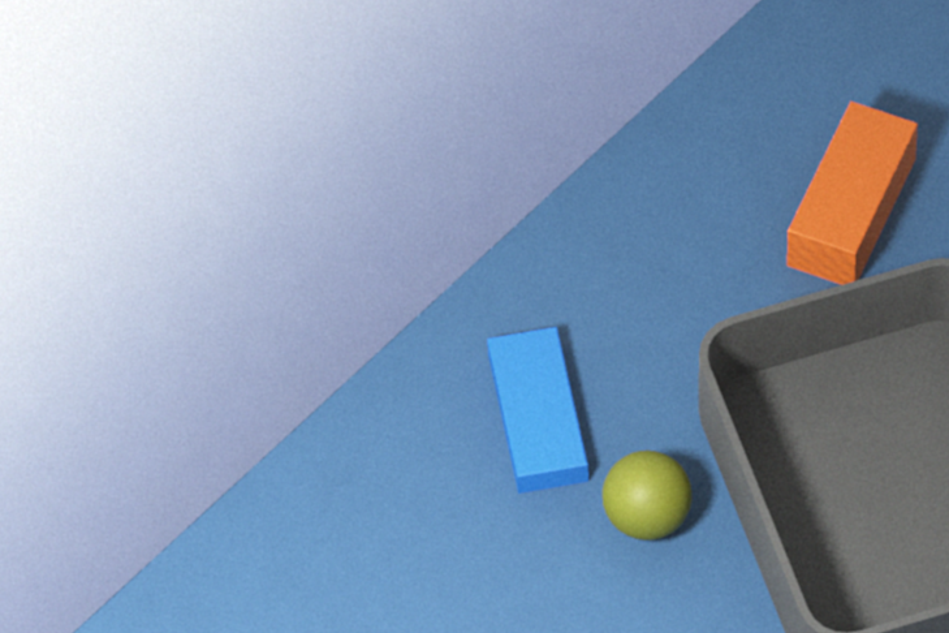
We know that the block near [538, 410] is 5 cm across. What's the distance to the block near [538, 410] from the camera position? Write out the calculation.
True size = 5.0 cm, as given
Endpoints: (501, 417), (573, 402)
Size in the image = sqrt((573 - 501)**2 + (417 - 402)**2) = 74 px
Focal length ~ 5930 px
Distance from the camera = focal length * true size / size in the image = 5930 * 5.0 / 74 = 400.7 cm
